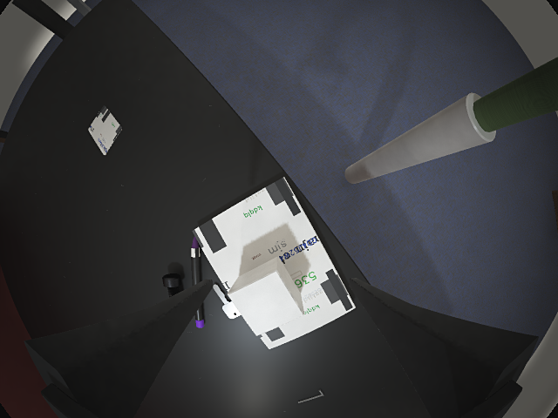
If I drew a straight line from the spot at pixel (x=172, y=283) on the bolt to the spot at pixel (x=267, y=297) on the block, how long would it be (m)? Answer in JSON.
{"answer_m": 0.129}
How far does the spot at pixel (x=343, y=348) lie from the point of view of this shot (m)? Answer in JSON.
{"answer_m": 0.243}
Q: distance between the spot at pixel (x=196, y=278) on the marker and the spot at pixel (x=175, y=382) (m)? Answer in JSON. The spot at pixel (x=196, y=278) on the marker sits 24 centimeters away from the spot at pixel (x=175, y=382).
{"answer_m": 0.24}
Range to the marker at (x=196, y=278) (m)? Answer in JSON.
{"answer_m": 0.239}
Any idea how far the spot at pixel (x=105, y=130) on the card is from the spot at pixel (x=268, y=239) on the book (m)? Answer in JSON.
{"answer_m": 0.323}
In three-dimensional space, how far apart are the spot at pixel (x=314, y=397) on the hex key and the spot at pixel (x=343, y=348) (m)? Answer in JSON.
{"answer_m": 0.115}
